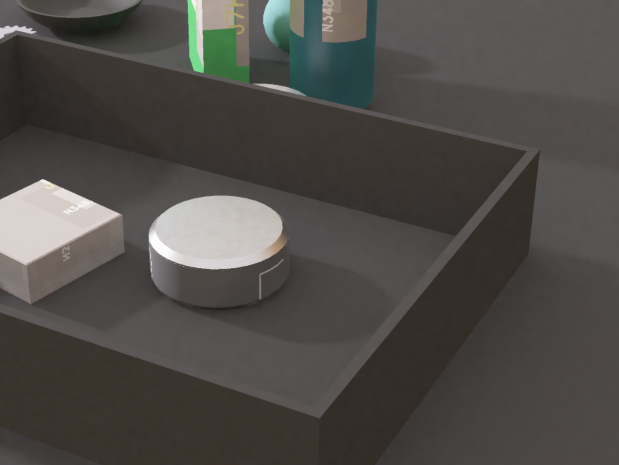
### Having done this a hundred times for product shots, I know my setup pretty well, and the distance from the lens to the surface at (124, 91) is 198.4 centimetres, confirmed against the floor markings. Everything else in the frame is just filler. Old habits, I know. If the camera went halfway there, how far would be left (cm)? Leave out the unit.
99.2

